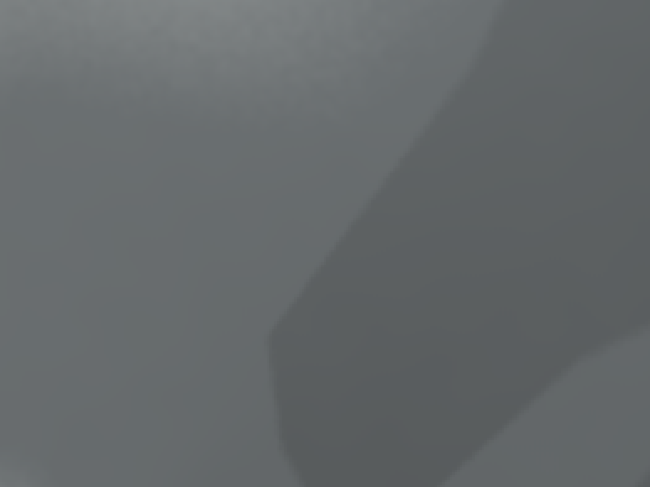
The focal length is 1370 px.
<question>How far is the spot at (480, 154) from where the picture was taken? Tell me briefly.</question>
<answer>13.4 cm from the camera.</answer>
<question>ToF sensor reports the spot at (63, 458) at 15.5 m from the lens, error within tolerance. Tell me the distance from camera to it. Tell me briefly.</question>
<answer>Roughly 15.5 cm. The 15.5 m figure must have the wrong number or unit.</answer>
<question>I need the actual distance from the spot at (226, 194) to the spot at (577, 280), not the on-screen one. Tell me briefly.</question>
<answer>It comes to 3.6 cm.</answer>
